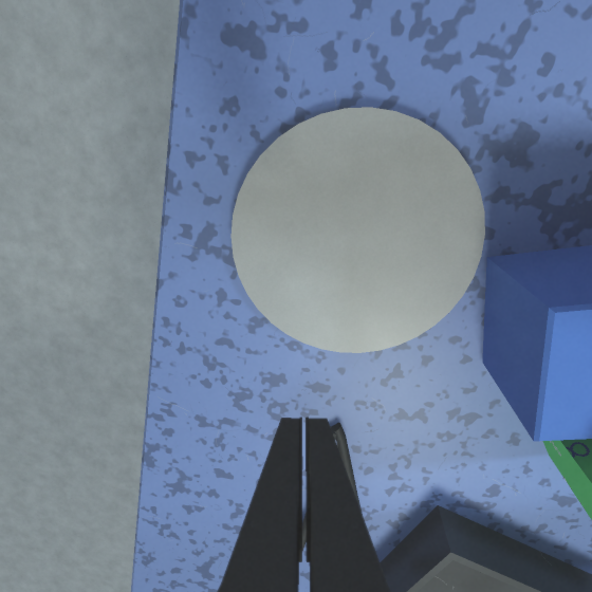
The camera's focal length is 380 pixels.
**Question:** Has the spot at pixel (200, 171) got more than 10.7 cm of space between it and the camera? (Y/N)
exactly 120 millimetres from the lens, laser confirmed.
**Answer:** Y

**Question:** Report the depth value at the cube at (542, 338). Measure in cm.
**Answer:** about 9.1 cm

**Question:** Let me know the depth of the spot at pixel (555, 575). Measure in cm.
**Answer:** about 16.5 cm

